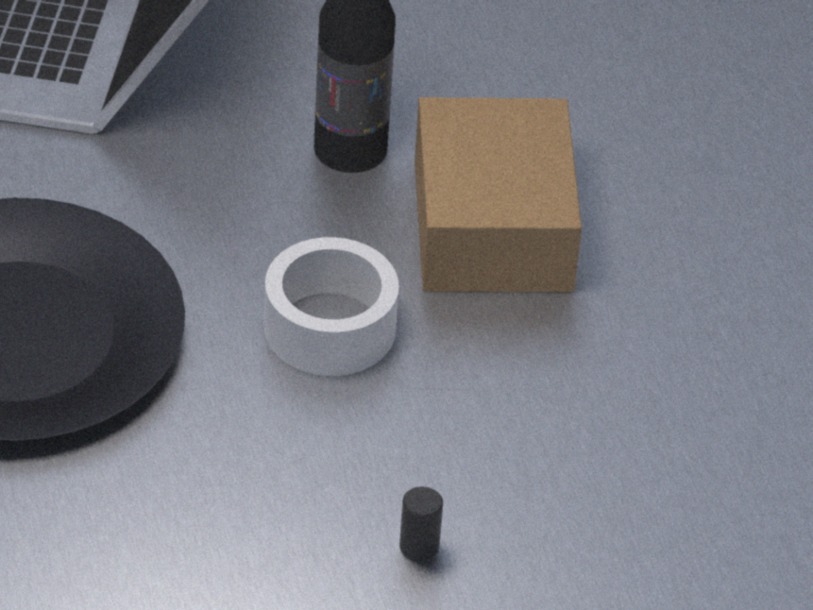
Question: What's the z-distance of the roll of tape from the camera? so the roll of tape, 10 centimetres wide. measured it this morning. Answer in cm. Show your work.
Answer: True span ≈ 10.0 cm (as stated)
Edge pixels: (264, 304), (396, 308)
Apparent span = √((396 − 264)² + (308 − 304)²) = 132 px
Focal length ≈ 3530 px
Depth = focal length × true span ÷ apparent span = 3530 × 10.0 ÷ 132 = 267.4 cm
